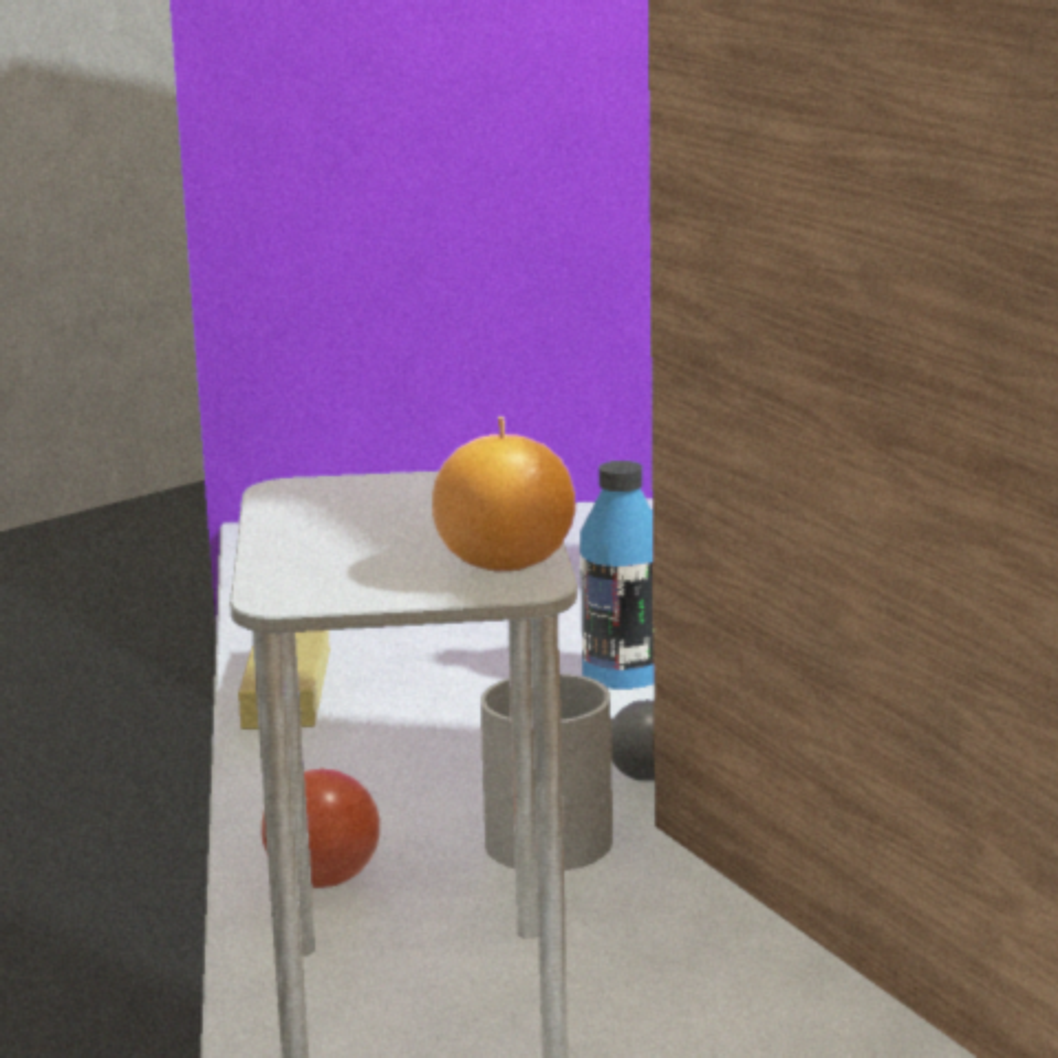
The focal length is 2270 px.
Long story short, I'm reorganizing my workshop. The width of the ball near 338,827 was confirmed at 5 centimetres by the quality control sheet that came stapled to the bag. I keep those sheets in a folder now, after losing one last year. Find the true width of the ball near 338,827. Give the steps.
Physical span = 5.0 cm, as given
Answer: 5.0 cm
